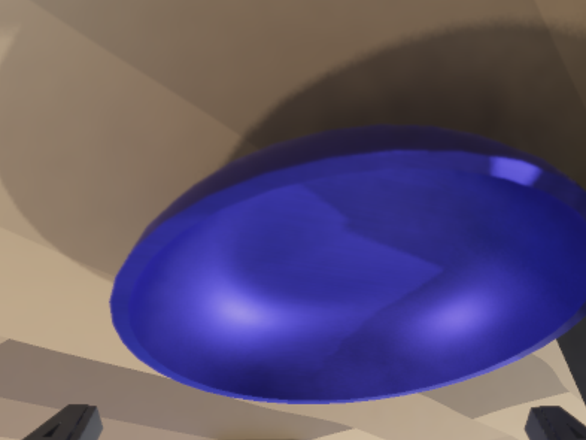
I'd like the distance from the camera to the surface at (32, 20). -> Around 6.5 cm.
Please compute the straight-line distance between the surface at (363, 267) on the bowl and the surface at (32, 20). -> Around 8.1 cm.
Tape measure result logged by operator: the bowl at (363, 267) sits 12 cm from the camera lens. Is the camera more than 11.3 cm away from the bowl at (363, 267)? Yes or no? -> Yes.
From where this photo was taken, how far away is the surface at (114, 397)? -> Around 19.8 cm.
